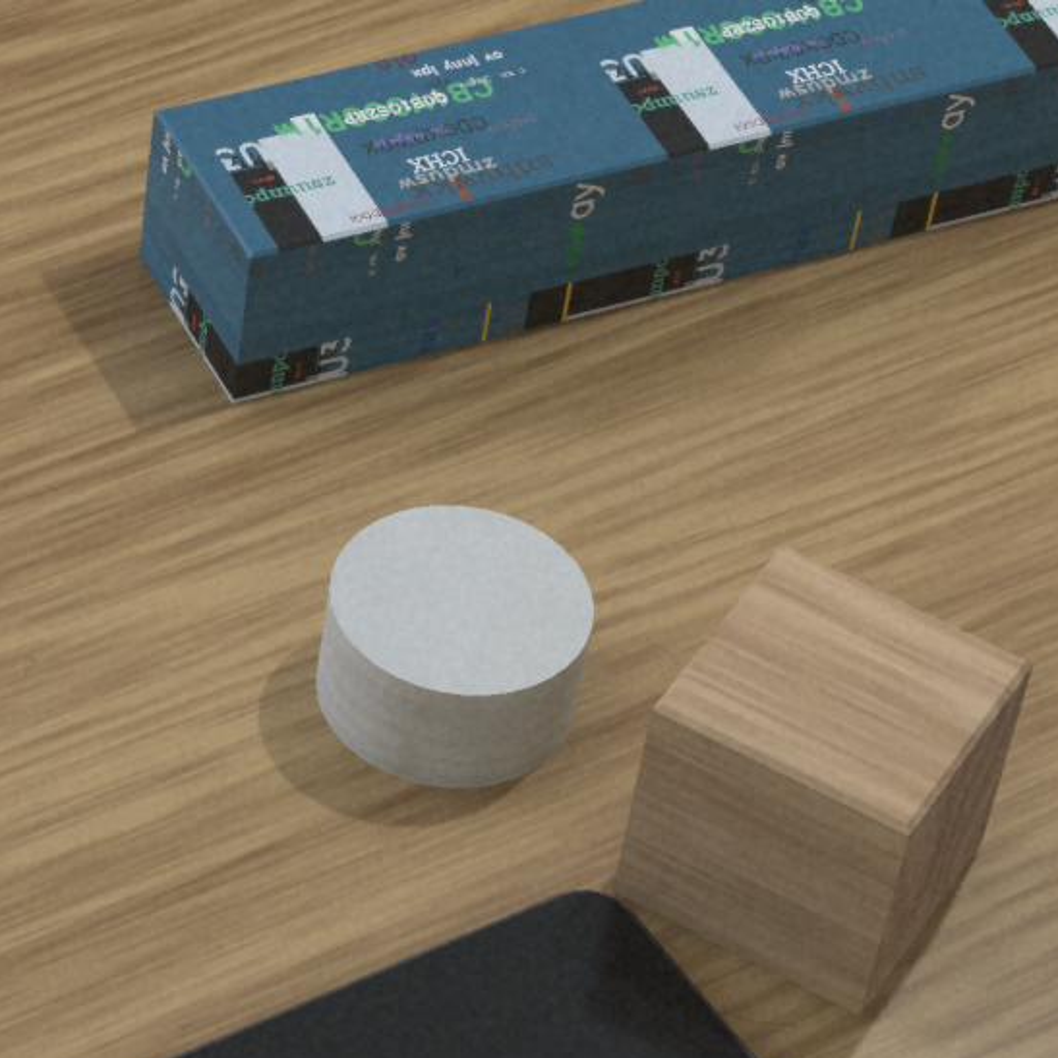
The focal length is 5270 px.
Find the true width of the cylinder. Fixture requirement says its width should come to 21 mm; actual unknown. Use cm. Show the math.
Depth ≈ 95.2 cm
Opposite edges: (323, 624), (582, 668)
Size in the image = √((582 − 323)² + (668 − 624)²) = 263 px
Actual size = depth × size in the image / focal length = 95.2 × 263 / 5270 = 4.8 cm
